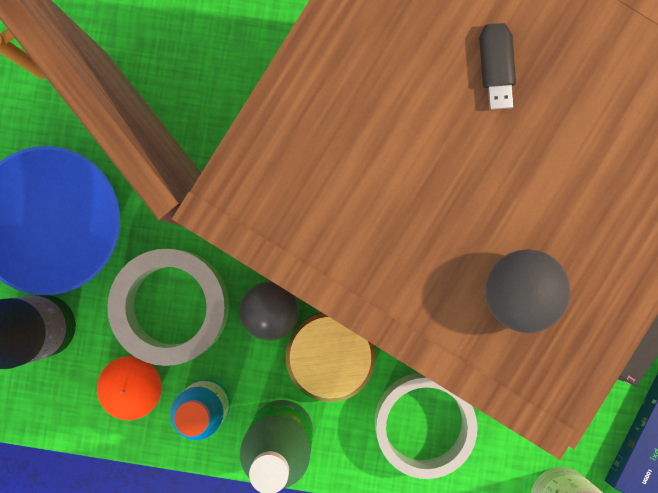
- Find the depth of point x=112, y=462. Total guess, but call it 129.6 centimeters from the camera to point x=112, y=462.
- The camera is 174.1 centimeters from point x=112, y=462.
